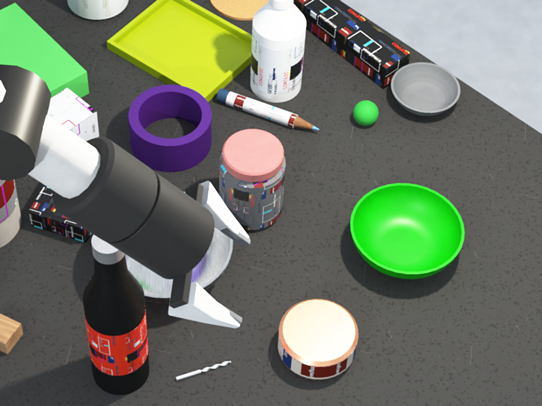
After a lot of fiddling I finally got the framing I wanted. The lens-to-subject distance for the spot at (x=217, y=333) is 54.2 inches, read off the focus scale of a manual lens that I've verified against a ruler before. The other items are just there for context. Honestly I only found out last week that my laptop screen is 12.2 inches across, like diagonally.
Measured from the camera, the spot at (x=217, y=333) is 54.2 inches away.
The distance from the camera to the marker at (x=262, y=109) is 61.6 inches.
